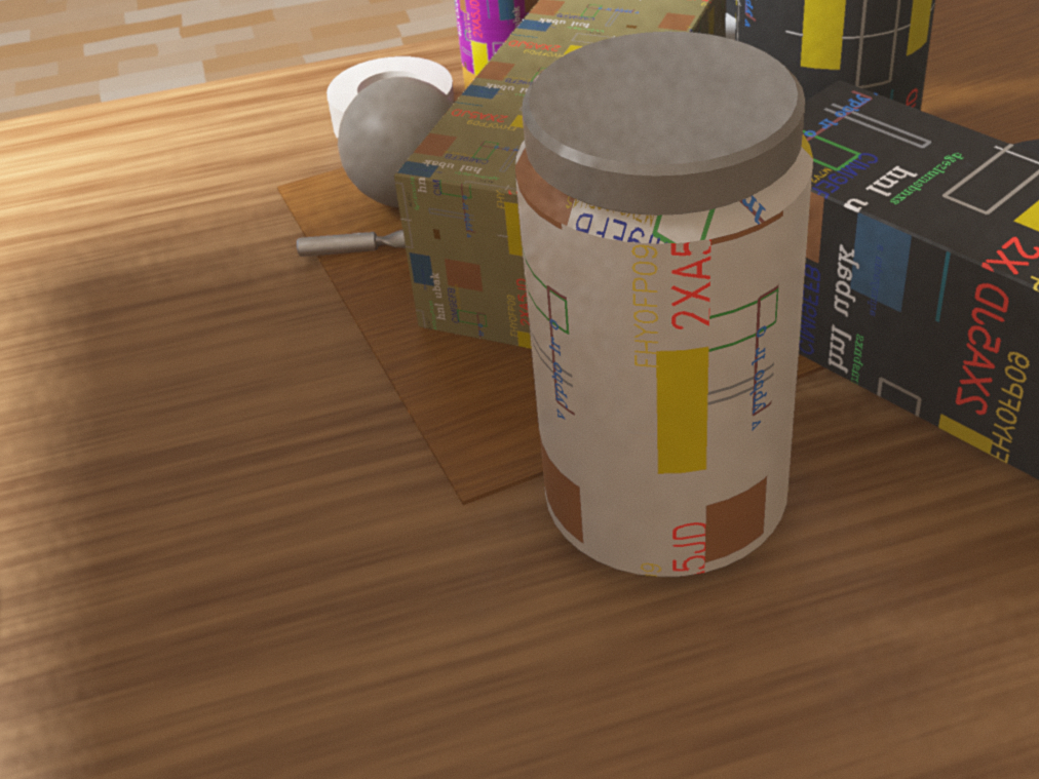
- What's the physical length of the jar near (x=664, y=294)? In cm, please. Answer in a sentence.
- The overall length of the jar near (x=664, y=294) works out to 16.4 cm.
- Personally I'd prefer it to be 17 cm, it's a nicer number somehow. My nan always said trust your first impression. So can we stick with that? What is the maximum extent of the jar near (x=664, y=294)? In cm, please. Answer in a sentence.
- Along its longest axis, the jar near (x=664, y=294) measures 16.4 cm.
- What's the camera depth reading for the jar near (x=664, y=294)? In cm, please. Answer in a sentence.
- The camera is separated from the jar near (x=664, y=294) by 34.5 cm.
